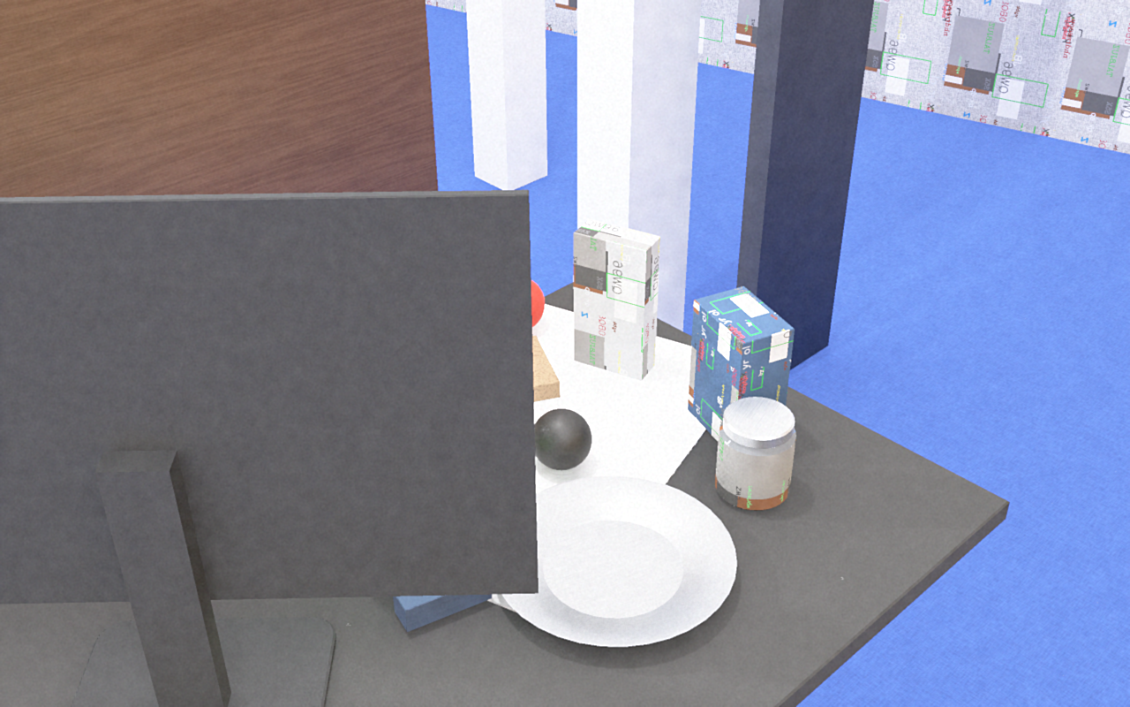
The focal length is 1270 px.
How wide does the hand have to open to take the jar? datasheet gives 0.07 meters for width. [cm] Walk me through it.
Actual size = 7.0 cm (from the question)
There's nothing to calculate: the width is 7.0 cm.
